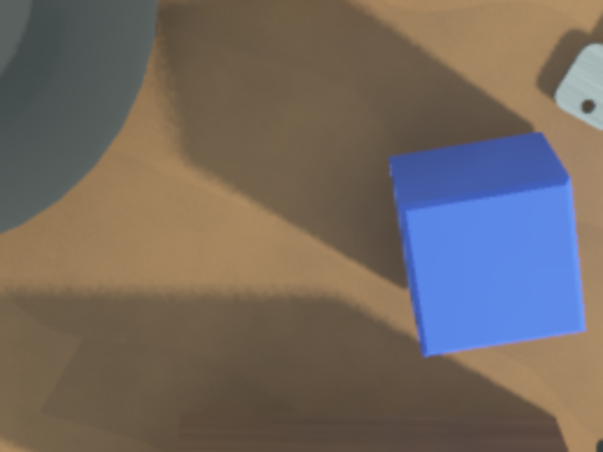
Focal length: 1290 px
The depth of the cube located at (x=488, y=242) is 316 mm.
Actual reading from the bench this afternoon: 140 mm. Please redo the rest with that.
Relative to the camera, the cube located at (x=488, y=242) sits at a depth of 140 mm.
